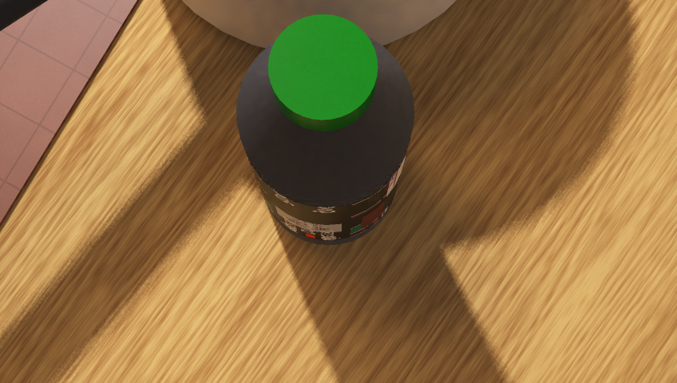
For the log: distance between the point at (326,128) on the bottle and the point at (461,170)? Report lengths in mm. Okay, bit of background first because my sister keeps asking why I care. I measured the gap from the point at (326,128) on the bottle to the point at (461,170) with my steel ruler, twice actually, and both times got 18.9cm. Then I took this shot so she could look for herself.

189 mm

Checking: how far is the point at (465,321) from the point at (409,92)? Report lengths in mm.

159 mm

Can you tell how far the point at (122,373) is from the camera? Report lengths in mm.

That's 526 mm.

